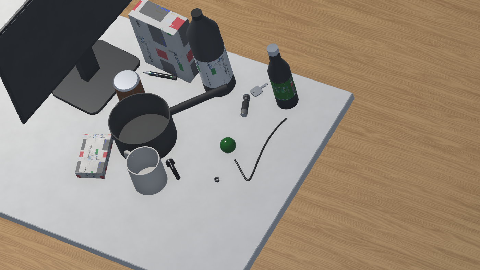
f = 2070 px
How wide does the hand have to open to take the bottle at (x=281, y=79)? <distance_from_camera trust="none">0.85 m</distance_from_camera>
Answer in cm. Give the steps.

Depth ≈ 545.9 cm
Opposite edges: (269, 79), (291, 73)
Size in pixels = √((291 − 269)² + (79 − 73)²) = 23 px
Real size = depth × size in pixels / focal length = 545.9 × 23 / 2070 = 6.1 cm
